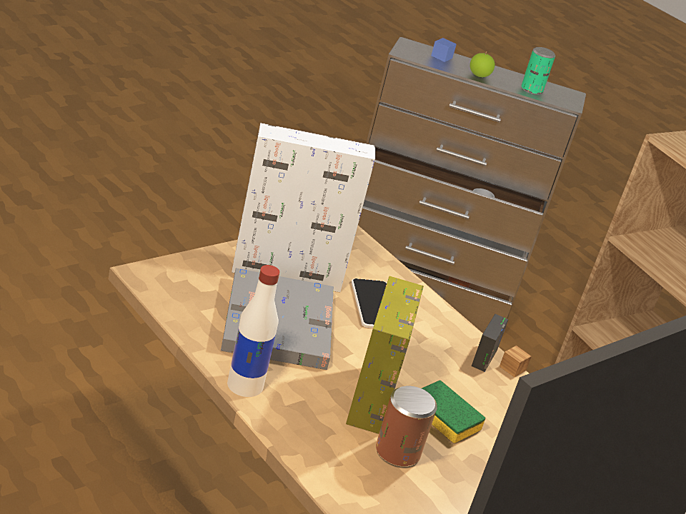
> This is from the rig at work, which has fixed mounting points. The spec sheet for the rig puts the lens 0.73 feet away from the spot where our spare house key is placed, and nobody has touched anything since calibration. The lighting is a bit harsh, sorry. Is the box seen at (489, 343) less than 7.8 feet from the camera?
Yes.
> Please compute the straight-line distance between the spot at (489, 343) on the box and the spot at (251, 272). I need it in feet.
About 1.5 feet.
